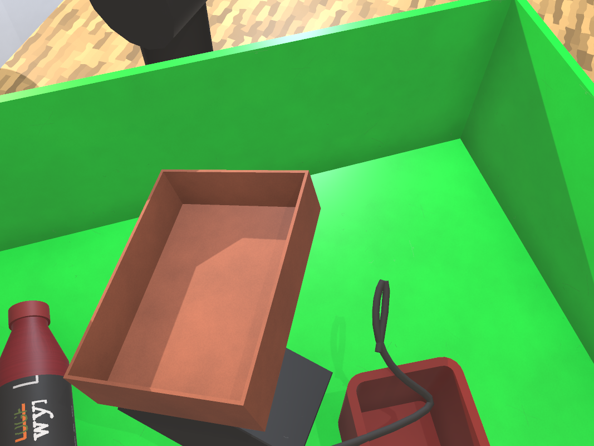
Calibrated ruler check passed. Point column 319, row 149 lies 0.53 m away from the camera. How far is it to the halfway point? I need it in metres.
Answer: 0.265 m.
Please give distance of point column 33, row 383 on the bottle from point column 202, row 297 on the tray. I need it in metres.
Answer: 0.14 m.
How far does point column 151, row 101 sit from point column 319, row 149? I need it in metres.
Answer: 0.169 m.
